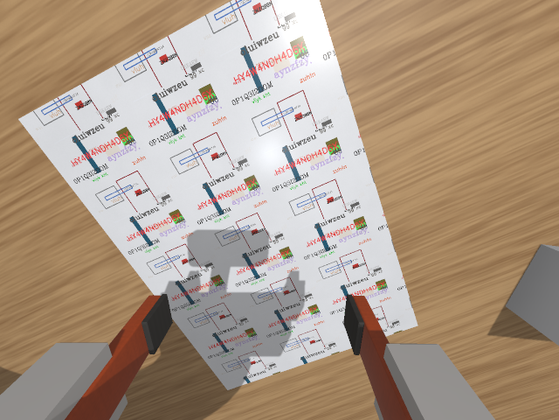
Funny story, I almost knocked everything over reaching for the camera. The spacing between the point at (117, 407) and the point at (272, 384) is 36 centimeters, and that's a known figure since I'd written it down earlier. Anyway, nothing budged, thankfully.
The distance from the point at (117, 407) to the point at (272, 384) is 36 centimeters.
